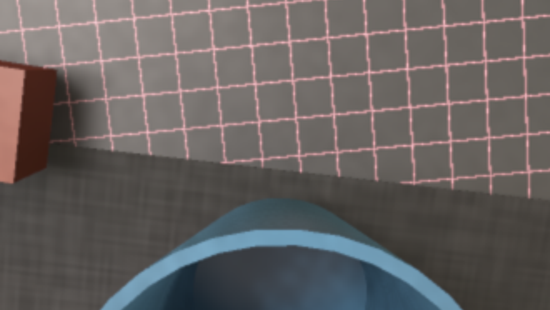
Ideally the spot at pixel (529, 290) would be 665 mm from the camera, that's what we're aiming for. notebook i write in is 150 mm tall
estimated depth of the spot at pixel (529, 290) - 257 mm
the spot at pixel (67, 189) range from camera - 254 mm
